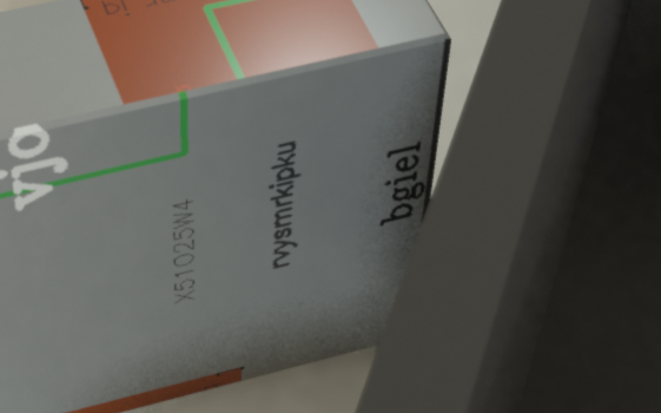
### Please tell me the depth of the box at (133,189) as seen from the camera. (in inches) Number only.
10.7

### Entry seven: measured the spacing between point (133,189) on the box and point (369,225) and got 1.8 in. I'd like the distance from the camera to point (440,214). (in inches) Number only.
7.3

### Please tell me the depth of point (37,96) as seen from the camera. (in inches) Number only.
10.3

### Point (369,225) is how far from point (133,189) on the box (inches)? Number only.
1.8

